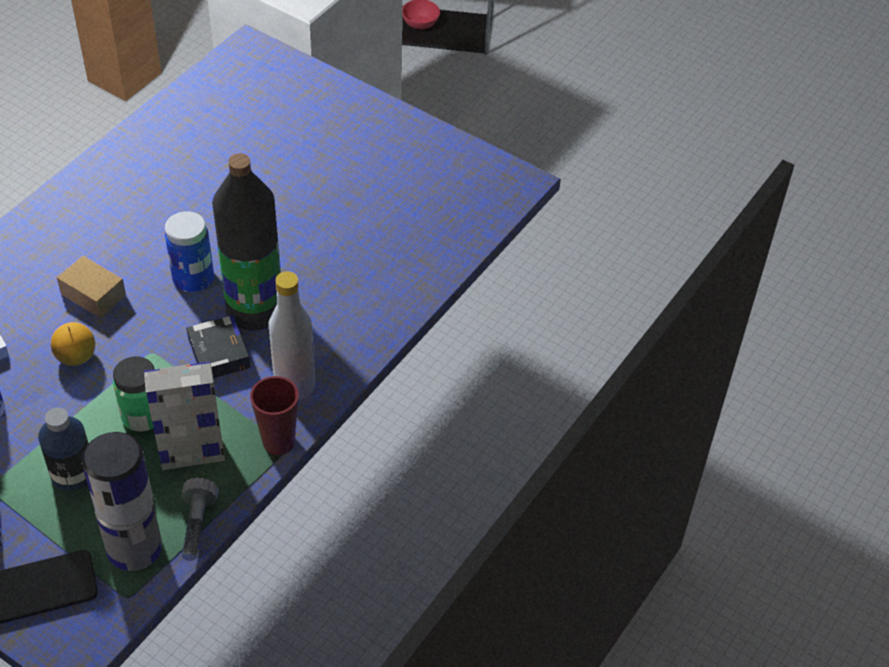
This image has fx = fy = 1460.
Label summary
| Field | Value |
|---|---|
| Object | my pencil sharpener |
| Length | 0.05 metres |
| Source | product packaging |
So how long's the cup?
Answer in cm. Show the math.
Distance ≈ 203.1 cm
Endpoints: (274, 376), (274, 454)
Size in pixels = 454 − 376 = 78 px
Real size = distance × size in pixels / focal length = 203.1 × 78 / 1460 = 10.9 cm
